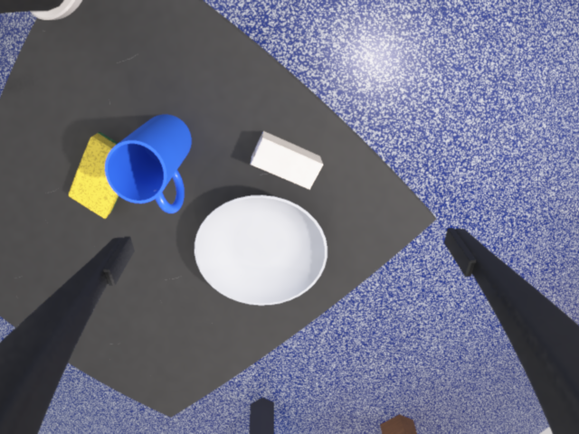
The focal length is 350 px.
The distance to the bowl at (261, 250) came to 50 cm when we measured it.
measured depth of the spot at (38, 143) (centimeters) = 41
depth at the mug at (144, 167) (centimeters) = 40
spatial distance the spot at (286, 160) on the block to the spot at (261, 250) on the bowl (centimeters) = 15
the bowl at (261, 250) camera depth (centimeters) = 50
